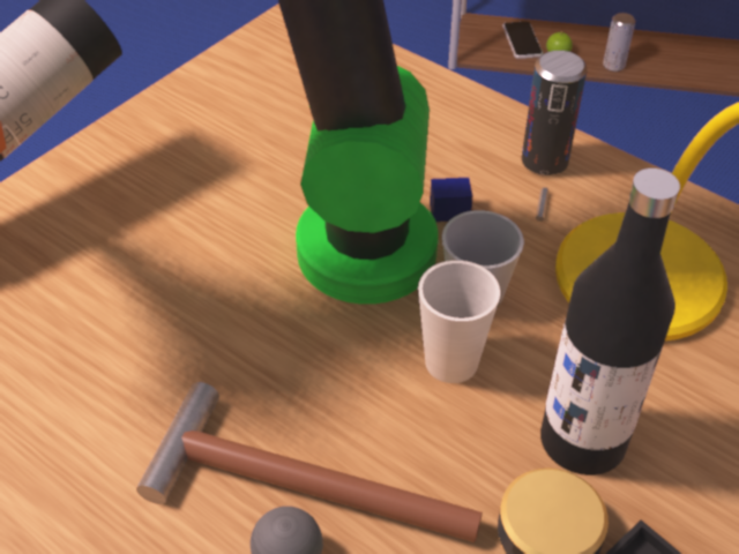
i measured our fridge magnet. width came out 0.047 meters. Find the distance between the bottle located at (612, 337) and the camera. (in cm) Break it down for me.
Physical size ≈ 7.3 cm
Edge pixels: (569, 305), (665, 337)
Size in the image = √((665 - 569)² + (337 - 305)²) = 101 px
Focal length ≈ 1030 px
Depth = focal length × physical size / size in the image = 1030 × 7.3 / 101 = 74.4 cm
